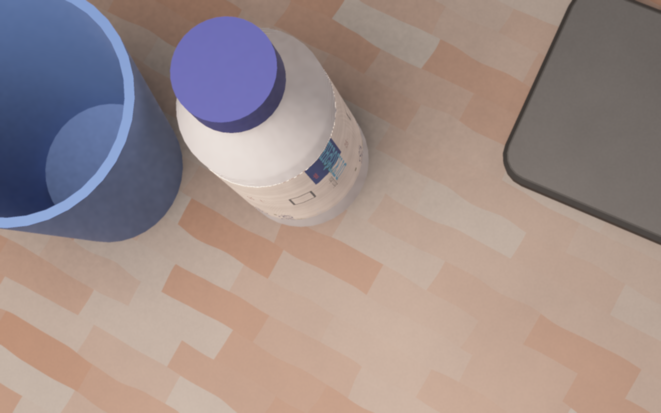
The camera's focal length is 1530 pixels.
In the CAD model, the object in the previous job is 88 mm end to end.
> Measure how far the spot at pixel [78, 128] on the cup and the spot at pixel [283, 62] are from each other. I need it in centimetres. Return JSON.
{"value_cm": 13.8}
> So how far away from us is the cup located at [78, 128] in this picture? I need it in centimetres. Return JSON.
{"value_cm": 55}
